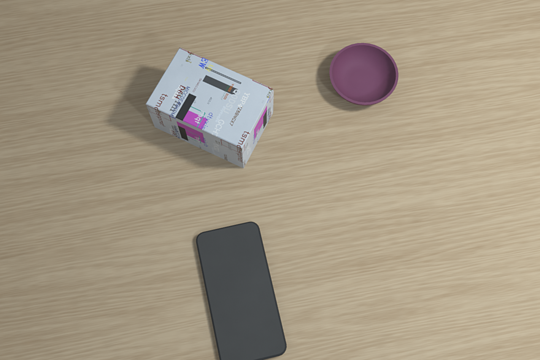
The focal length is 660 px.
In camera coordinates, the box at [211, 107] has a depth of 71.9 cm.
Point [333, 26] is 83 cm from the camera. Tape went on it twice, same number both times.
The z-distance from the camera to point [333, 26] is 83 cm.
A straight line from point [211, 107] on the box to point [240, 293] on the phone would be 20.5 cm long.
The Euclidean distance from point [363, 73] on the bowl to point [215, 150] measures 20.7 cm.
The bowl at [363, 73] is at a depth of 80.5 cm.
